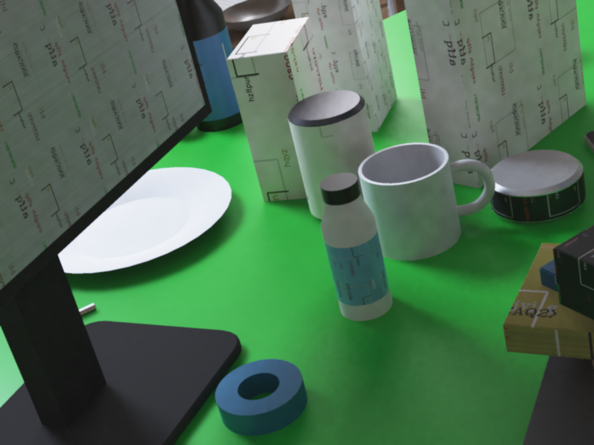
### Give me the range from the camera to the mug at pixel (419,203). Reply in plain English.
The range from the camera to the mug at pixel (419,203) is 90.8 cm.

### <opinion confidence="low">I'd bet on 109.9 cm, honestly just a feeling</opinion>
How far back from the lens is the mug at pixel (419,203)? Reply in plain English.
The camera sees the mug at pixel (419,203) at a depth of 90.8 cm.

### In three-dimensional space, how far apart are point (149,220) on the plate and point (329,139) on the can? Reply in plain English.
Measured in 3D, the distance from point (149,220) on the plate to point (329,139) on the can is 23.9 cm.

